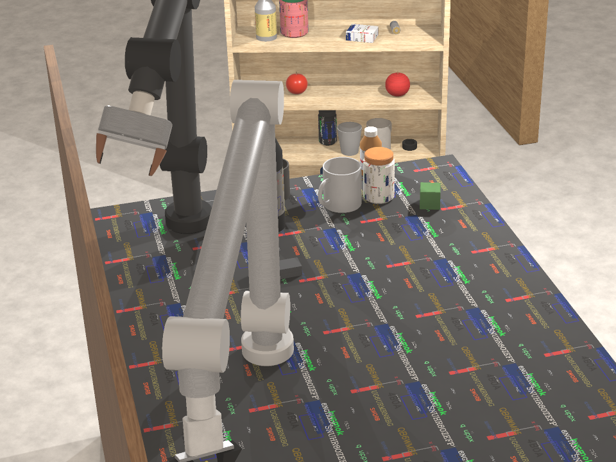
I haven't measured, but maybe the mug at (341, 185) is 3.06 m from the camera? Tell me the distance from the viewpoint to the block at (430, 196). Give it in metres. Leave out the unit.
2.82

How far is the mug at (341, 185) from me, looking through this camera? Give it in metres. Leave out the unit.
2.8

